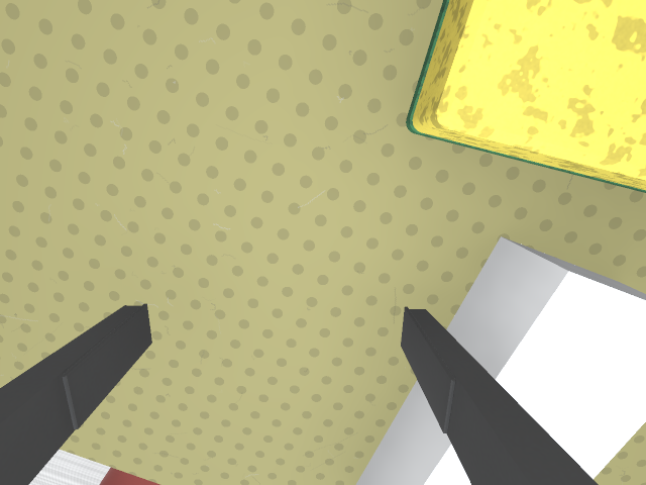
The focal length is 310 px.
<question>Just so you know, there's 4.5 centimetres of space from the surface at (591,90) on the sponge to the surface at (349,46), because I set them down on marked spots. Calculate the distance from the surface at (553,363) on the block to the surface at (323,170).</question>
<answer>About 6.4 centimetres</answer>
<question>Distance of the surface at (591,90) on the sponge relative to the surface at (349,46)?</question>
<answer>4.5 centimetres</answer>
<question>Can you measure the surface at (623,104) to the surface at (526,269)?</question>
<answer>About 3.3 centimetres</answer>
